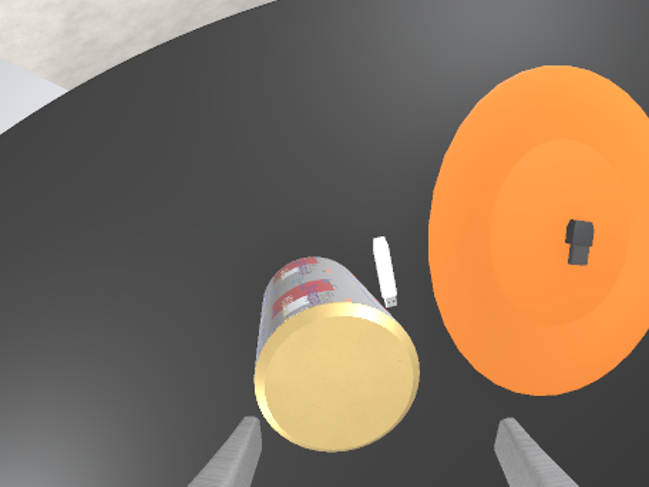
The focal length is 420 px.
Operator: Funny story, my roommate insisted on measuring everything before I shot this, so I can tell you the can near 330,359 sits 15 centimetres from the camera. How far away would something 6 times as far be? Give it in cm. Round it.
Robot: 90 centimetres.
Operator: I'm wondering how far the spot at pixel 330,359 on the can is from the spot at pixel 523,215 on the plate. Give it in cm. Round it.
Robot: 20 centimetres.
